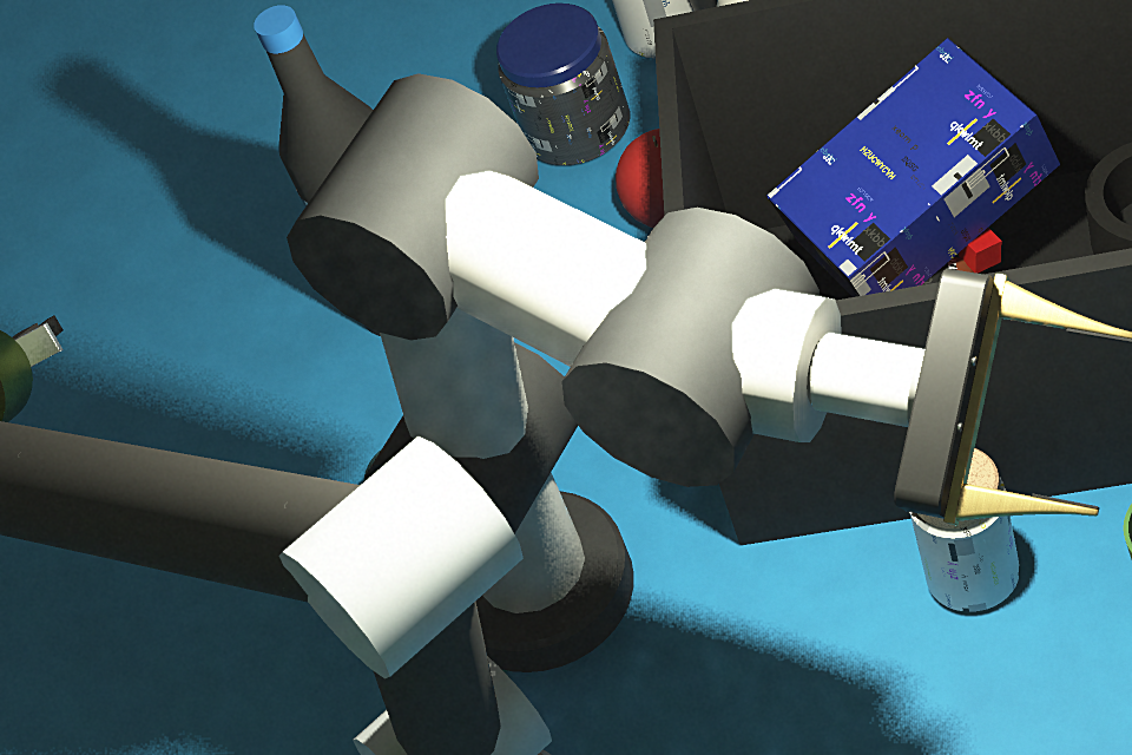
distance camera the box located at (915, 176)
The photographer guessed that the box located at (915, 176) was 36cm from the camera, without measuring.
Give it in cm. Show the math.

True size ≈ 11.4 cm
Opposite edges: (861, 114), (971, 240)
Size in pixels = sqrt((971 - 861)^2 + (240 - 114)^2) = 167 px
Focal length ≈ 2370 px
Depth = focal length * true size / size in pixels = 2370 * 11.4 / 167 = 161.8 cm
